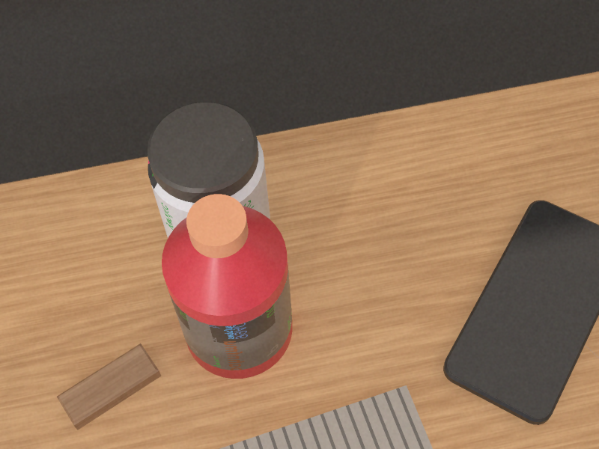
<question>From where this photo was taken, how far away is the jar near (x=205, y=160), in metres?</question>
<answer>0.534</answer>
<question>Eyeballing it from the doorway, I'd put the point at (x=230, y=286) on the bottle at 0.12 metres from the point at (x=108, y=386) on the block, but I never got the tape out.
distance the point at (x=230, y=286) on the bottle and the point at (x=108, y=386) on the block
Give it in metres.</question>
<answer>0.127</answer>
